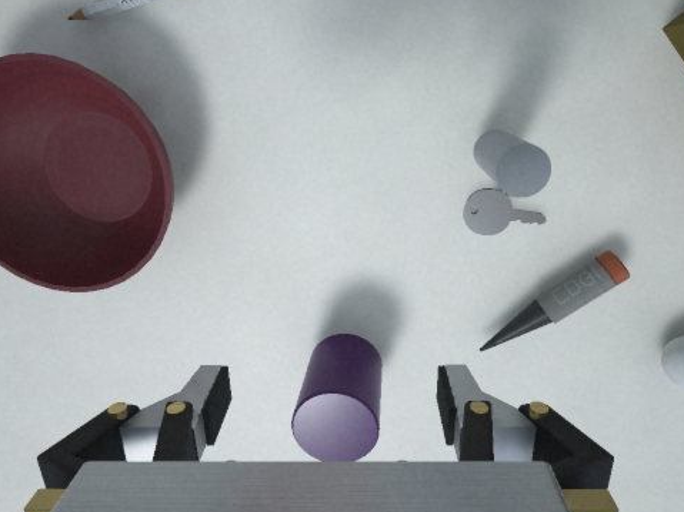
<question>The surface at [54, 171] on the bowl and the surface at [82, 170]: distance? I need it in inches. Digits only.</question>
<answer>0.6</answer>
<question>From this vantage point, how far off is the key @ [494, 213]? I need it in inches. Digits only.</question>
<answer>10.4</answer>
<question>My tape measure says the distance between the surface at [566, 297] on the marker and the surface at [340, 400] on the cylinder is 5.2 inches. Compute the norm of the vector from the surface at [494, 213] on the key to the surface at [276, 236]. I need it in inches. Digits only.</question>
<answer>4.9</answer>
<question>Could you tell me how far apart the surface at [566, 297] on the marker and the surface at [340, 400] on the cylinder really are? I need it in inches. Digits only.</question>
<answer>5.2</answer>
